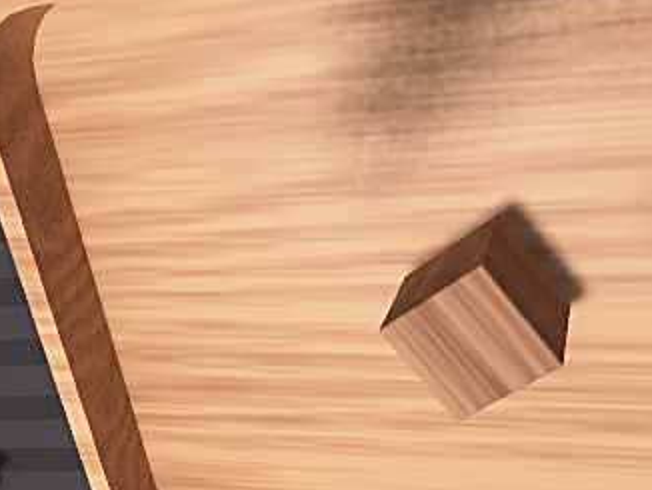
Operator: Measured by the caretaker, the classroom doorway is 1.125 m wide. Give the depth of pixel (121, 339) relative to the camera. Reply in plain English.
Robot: 0.254 m or so.
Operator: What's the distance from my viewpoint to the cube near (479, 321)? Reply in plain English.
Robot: Maybe 0.186 m.
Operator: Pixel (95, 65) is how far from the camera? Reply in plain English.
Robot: Roughly 0.221 m.
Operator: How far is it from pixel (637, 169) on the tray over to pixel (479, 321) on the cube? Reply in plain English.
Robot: They're about 0.048 m apart.
